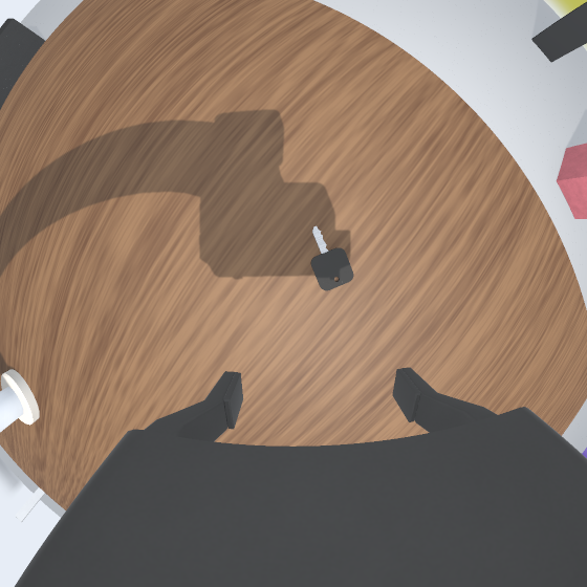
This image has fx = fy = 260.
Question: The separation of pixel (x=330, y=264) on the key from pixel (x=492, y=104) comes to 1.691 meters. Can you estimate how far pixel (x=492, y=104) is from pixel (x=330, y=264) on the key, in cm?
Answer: 169.1 cm.

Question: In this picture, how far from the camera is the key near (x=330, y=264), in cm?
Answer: ~21.4 cm.

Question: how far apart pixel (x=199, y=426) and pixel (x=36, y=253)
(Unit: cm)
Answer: ~33.6 cm.

